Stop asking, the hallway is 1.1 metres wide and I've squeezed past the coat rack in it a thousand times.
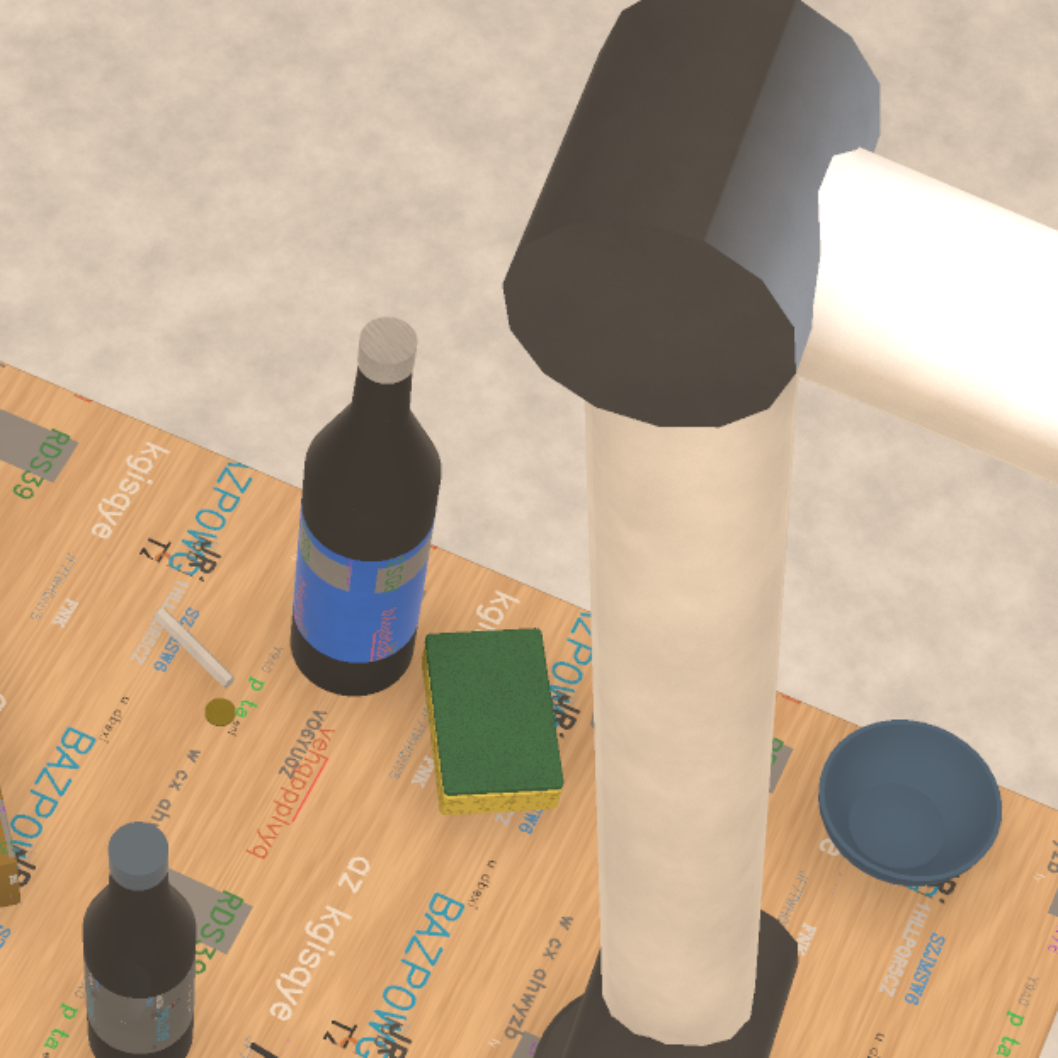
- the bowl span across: 0.1 metres
